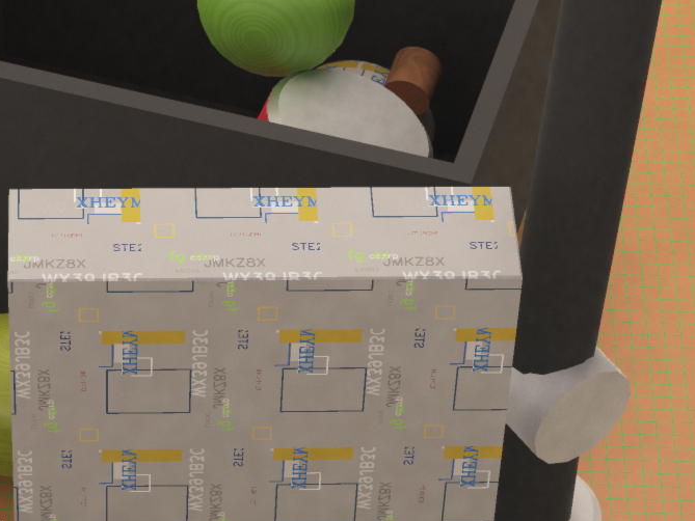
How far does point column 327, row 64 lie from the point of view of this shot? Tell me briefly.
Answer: The depth is 1.79m.
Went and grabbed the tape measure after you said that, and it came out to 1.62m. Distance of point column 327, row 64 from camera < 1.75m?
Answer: Yes.
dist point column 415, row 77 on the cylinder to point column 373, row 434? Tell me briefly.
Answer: It comes to 0.29m.
